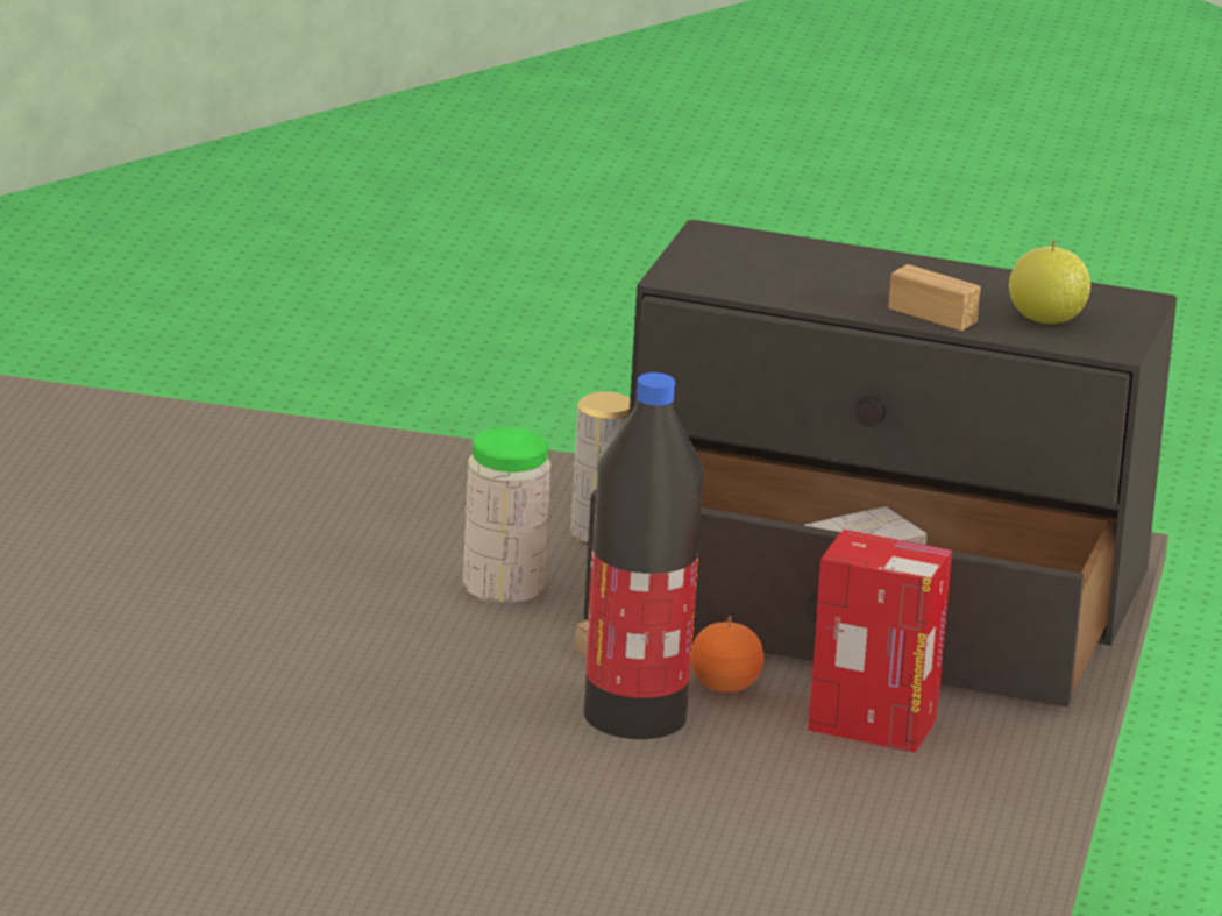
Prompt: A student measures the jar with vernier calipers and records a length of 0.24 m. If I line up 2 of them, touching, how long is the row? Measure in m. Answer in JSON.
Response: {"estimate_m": 0.48}

